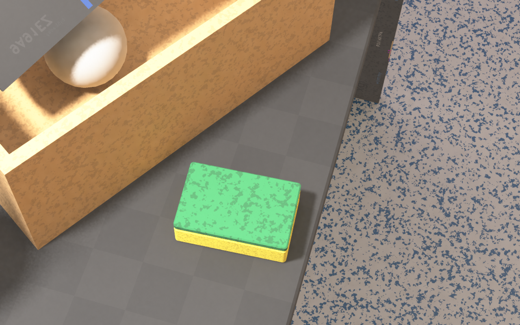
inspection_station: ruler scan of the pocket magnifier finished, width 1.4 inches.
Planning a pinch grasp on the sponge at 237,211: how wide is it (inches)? My estimate is 2.4 inches.
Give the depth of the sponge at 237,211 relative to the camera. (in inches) Looks like 28.2 inches.
